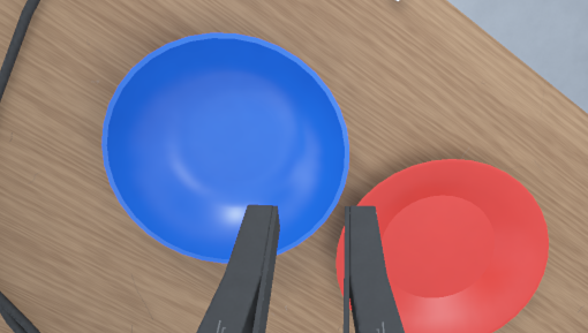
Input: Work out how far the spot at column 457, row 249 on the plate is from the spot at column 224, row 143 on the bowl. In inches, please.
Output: roughly 7.4 in
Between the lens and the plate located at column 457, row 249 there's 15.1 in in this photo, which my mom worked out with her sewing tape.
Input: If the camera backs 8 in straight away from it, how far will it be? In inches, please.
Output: 23.1 in
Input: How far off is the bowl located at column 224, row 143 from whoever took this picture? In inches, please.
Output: roughly 14.1 in
